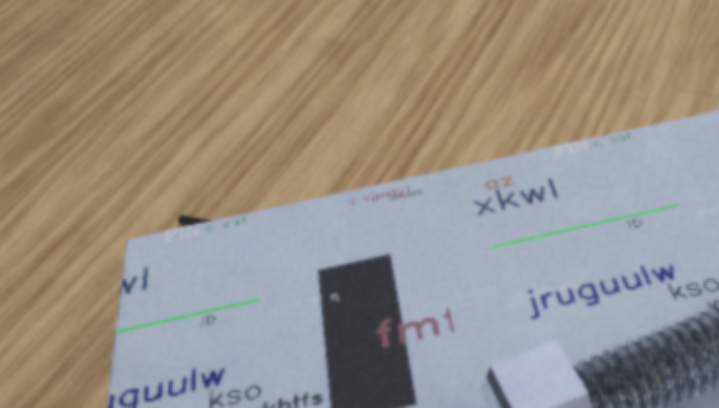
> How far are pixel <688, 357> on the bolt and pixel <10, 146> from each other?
In the real scene, pixel <688, 357> on the bolt and pixel <10, 146> are separated by 28 cm, point to point.
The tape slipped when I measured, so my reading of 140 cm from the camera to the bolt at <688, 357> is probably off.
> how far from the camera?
The z-distance from the camera to the bolt at <688, 357> is 15.6 cm.
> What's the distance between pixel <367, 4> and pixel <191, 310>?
The vector from pixel <367, 4> to pixel <191, 310> has a length of 22.4 cm.
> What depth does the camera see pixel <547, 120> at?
The distance from the camera to pixel <547, 120> is 32.8 cm.
